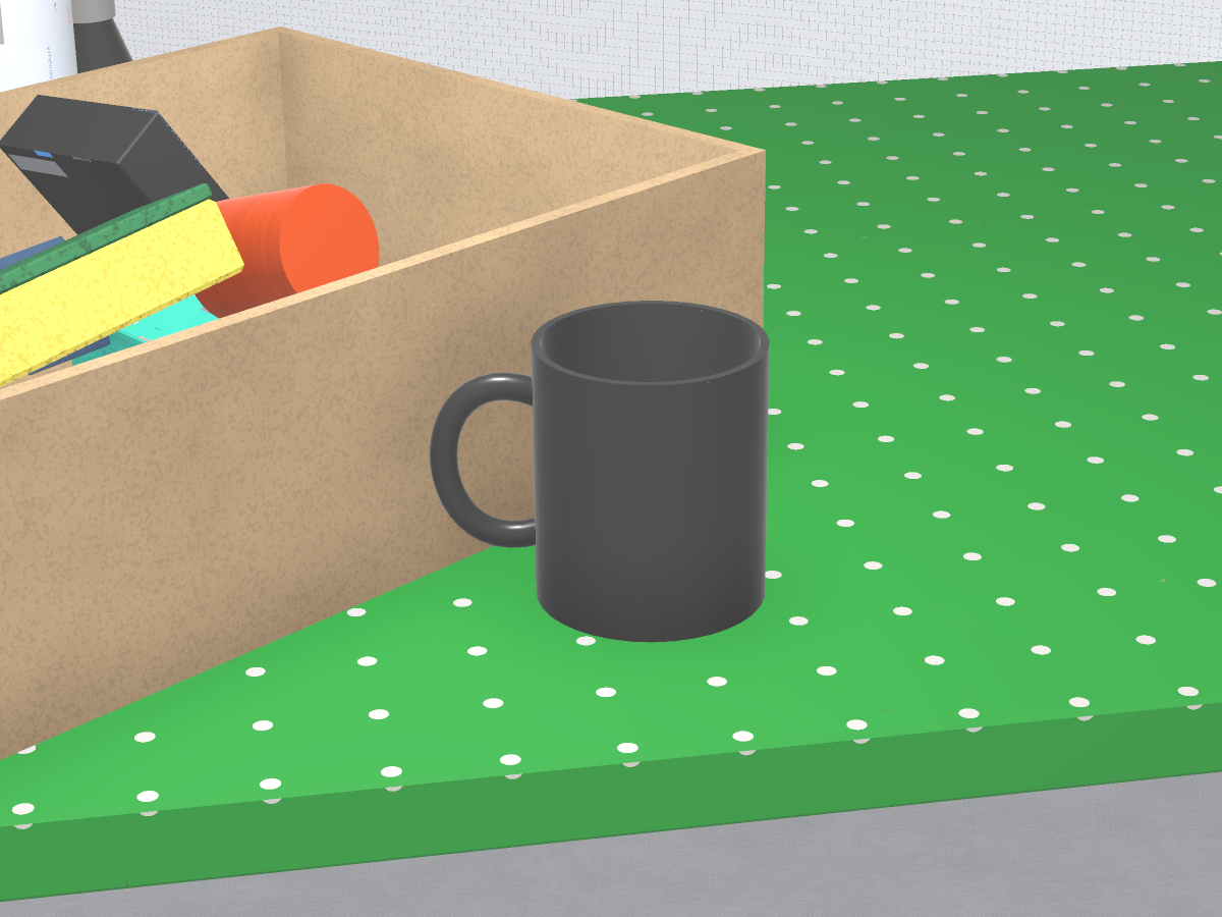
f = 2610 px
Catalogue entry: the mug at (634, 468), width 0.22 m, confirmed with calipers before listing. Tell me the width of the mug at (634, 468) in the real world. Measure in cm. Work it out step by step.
Actual span = 22.0 cm (from the question)
No estimate is needed, so the answer is 22.0 cm.
